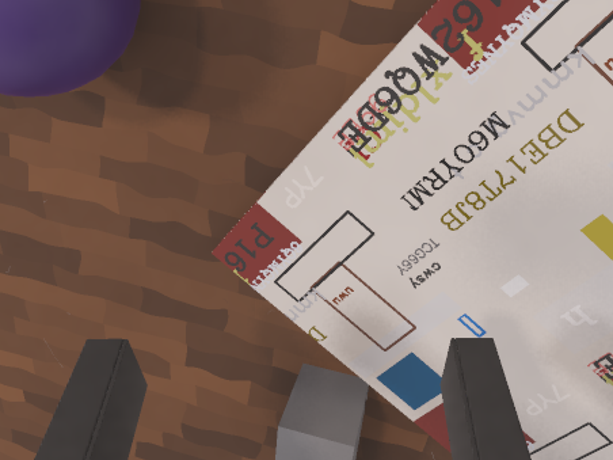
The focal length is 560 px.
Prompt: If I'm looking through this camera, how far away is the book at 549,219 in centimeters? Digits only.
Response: 14.9

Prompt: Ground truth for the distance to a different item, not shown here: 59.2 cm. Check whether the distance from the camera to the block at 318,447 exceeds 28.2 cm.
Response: nope

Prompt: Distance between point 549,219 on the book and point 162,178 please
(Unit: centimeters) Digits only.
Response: 12.1

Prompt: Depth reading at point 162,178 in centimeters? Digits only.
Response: 18.7

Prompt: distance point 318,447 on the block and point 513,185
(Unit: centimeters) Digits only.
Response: 10.3

